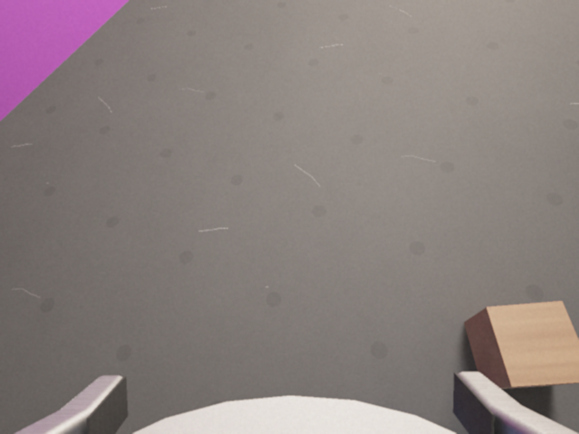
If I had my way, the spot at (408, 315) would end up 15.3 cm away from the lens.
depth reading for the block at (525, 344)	12.6 cm
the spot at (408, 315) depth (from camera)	16.1 cm
